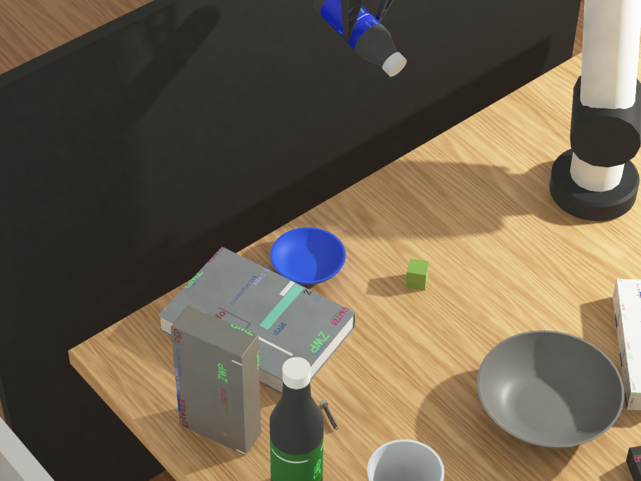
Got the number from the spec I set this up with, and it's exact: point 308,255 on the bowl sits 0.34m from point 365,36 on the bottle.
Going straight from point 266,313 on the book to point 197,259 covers 0.51m.
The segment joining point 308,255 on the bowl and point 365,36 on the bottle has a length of 0.34m.
